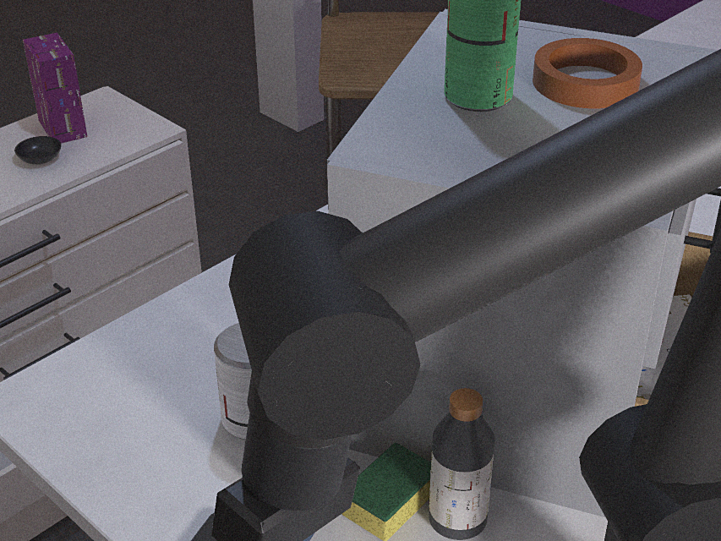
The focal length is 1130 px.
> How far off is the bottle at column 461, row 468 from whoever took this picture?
Depth: 1.035 m.
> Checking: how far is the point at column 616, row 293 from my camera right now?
The camera is 0.958 m from the point at column 616, row 293.
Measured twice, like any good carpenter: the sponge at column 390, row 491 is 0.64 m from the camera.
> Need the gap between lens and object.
It's 0.64 m away.
